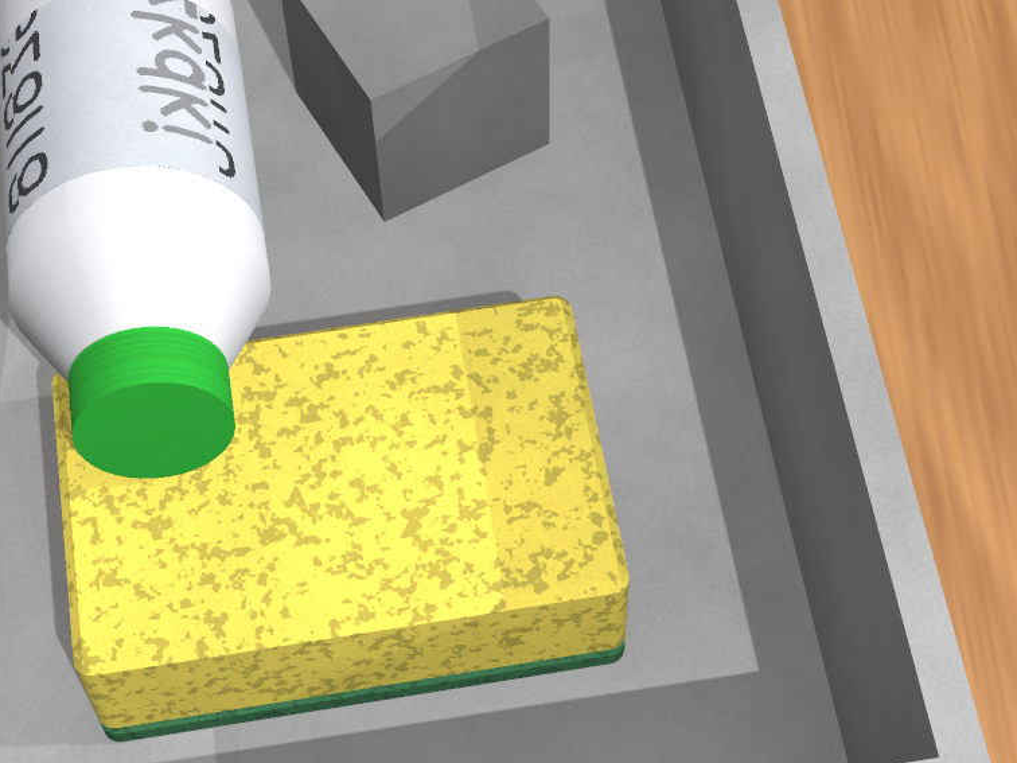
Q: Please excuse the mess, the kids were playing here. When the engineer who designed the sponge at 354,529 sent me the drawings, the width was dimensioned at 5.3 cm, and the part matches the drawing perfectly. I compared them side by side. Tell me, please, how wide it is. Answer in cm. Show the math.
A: True size ~ 5.3 cm (given)
There's nothing to calculate: the width is 5.3 cm.
